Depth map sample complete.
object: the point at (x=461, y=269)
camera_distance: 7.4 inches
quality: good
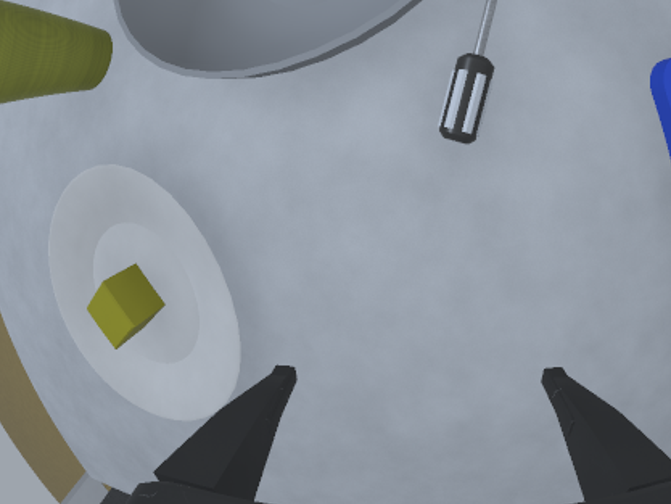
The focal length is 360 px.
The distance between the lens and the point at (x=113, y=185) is 8.3 inches.
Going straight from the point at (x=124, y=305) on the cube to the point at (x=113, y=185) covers 3.1 inches.
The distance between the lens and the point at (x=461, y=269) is 7.4 inches.
